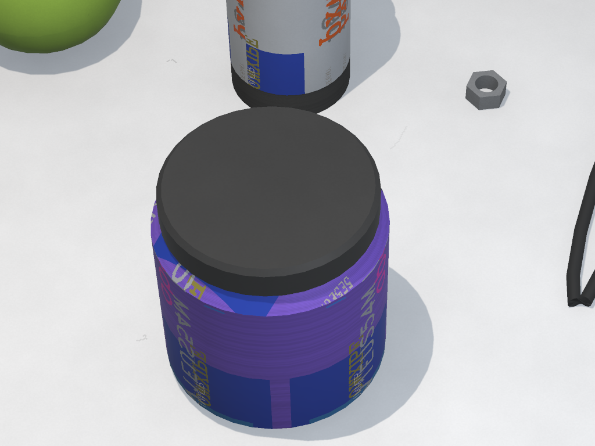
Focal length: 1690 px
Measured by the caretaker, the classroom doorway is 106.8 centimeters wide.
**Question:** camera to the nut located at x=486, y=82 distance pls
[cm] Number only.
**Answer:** 76.9

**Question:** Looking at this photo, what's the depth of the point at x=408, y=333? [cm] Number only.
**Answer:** 68.5

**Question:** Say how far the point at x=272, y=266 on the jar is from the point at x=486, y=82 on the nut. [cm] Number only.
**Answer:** 22.3

